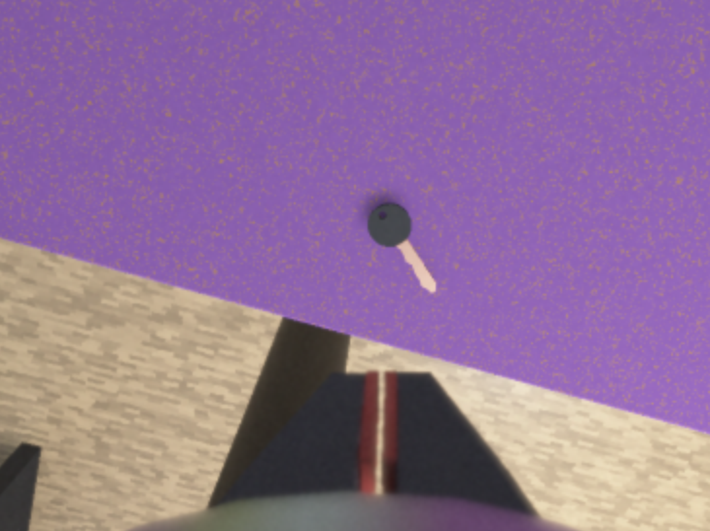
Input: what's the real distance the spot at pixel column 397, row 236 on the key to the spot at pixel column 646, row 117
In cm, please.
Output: 13
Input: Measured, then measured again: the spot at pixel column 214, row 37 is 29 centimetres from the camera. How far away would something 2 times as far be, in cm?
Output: 58
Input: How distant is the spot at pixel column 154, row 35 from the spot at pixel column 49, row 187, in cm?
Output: 9
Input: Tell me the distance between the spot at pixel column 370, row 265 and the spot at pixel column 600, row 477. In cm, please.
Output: 131
